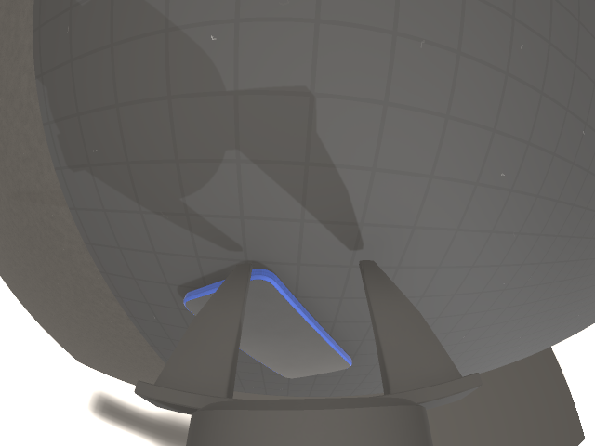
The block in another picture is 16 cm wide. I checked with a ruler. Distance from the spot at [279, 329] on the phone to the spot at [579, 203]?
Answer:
Around 26.7 cm
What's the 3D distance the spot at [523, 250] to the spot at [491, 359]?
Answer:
Around 26.6 cm
